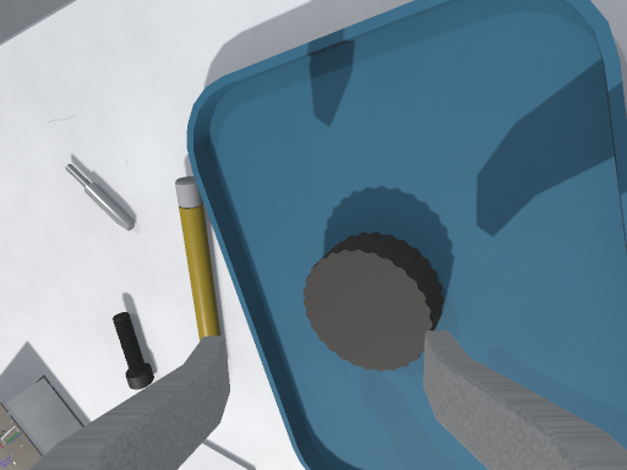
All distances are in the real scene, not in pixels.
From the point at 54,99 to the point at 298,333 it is 177 mm.
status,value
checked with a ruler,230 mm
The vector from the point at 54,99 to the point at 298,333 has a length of 230 mm.
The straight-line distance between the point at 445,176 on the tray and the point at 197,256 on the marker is 160 mm.
